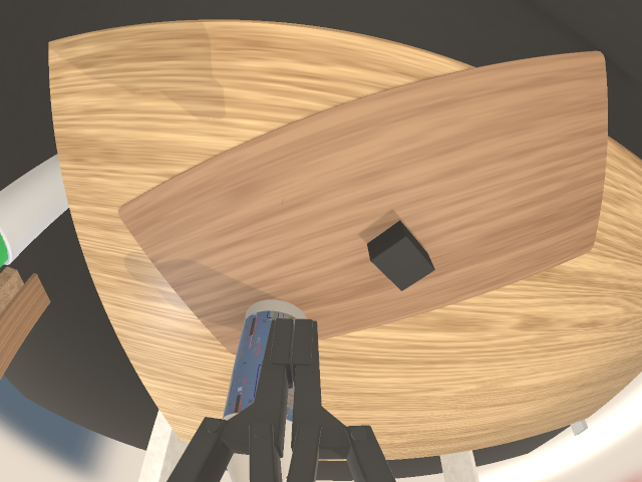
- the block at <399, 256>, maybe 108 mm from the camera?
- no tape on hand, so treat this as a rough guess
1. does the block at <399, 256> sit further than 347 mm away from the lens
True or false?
false
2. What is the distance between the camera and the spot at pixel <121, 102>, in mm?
182 mm from the camera.
